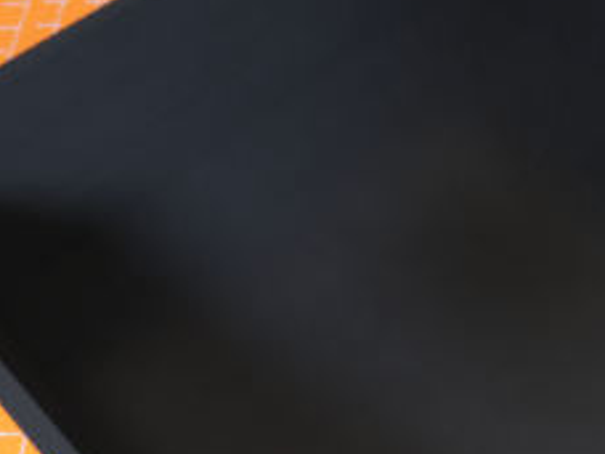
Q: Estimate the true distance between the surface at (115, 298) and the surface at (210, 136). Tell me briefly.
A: Around 7.1 centimeters.
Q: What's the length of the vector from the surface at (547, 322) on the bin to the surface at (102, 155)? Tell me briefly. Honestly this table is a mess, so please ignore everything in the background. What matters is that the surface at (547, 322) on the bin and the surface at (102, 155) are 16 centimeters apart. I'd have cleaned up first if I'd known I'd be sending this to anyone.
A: Based on your figure, 16 centimeters.
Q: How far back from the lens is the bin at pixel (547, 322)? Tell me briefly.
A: That's 25.5 centimeters.
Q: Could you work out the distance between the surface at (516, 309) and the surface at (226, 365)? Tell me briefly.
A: 9.8 centimeters
